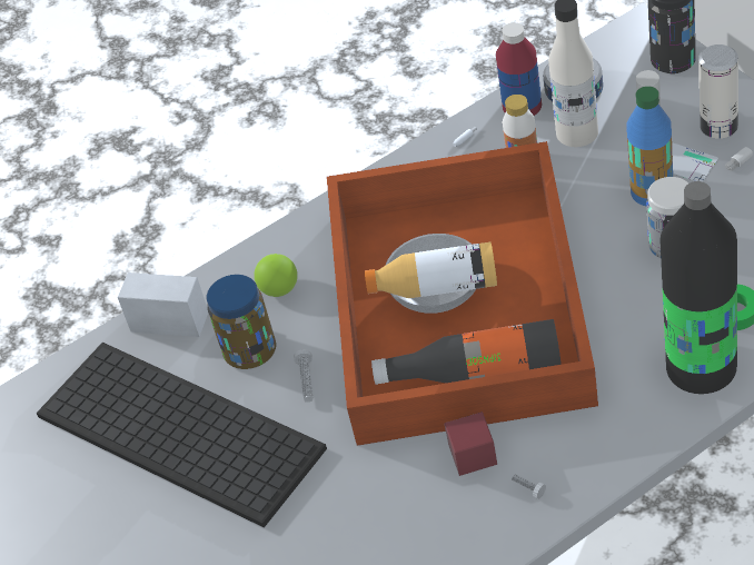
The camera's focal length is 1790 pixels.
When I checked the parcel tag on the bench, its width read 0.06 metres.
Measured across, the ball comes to 0.05 metres.
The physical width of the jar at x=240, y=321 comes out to 0.07 metres.
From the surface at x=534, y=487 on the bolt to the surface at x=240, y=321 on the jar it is 0.42 metres.
